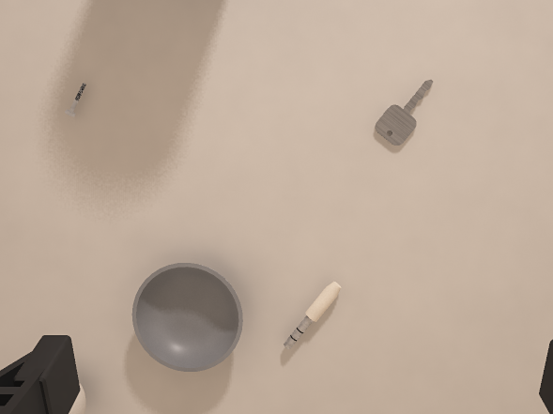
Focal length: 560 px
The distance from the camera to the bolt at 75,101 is 41.5 cm.
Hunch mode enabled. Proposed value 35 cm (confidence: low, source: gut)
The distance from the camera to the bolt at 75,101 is 41.5 cm.
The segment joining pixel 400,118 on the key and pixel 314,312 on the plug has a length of 15.2 cm.
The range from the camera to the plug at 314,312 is 41.1 cm.
